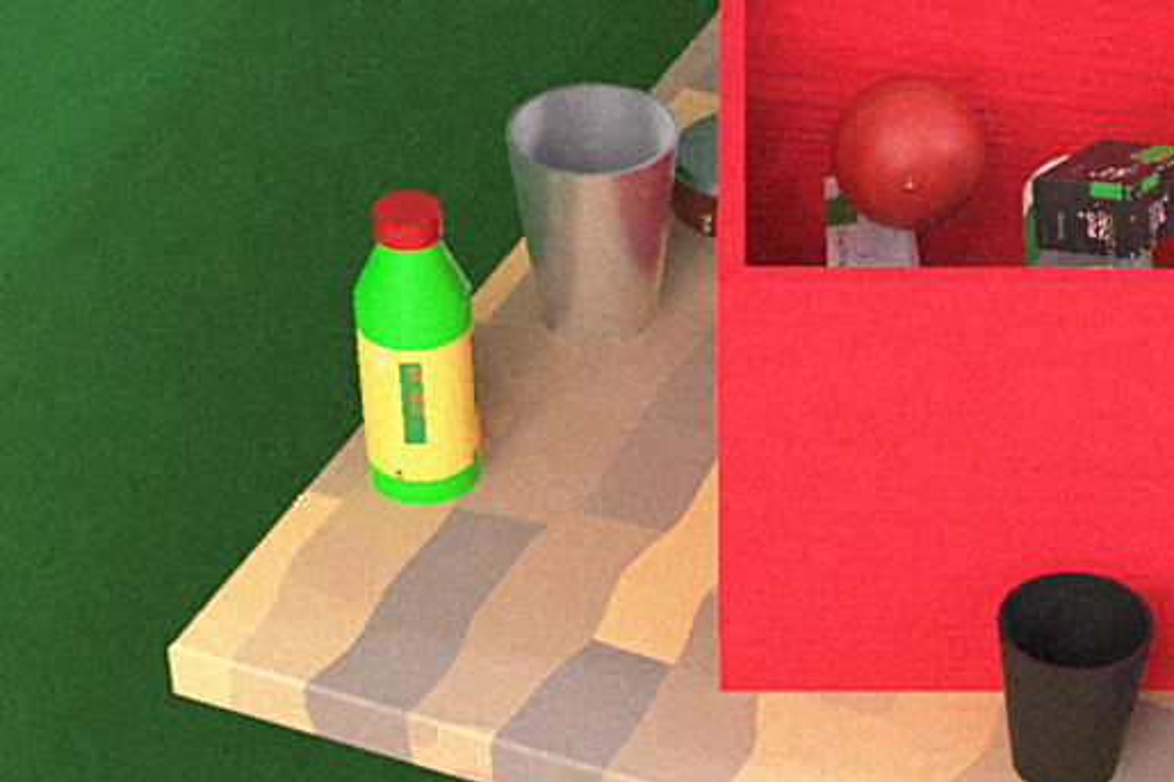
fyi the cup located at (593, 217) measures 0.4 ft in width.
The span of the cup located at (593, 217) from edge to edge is 0.4 ft.
